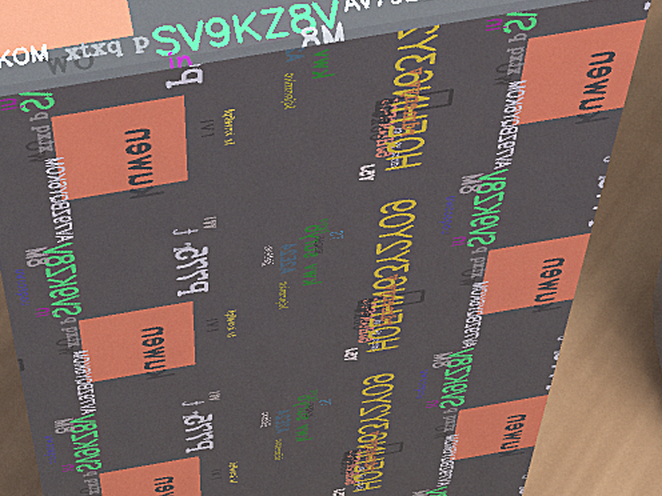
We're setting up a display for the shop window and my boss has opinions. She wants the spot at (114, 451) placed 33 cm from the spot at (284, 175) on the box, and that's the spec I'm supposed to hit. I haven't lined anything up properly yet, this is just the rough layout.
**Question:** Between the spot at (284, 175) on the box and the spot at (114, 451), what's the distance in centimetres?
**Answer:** 8 cm

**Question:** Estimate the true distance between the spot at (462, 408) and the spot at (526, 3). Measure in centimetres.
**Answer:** 11 cm

